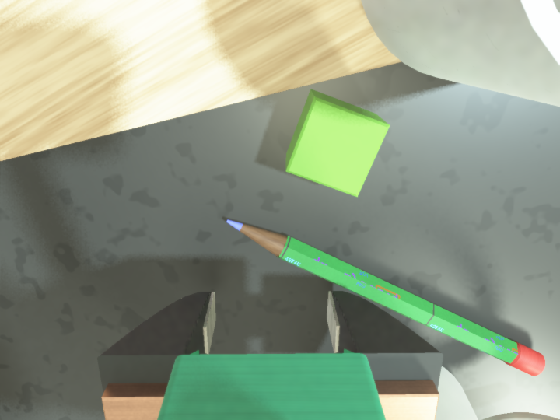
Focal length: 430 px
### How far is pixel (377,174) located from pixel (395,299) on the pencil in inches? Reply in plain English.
In the real scene, pixel (395,299) on the pencil and pixel (377,174) are separated by 1.9 inches, point to point.

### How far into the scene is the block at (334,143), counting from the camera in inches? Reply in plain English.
In camera coordinates, the block at (334,143) has a depth of 5.2 inches.

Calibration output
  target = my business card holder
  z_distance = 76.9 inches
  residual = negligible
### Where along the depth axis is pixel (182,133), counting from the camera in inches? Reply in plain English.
The distance from the camera to pixel (182,133) is 6.1 inches.

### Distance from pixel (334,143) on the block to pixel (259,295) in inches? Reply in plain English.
The direct distance between pixel (334,143) on the block and pixel (259,295) works out to 3.1 inches.

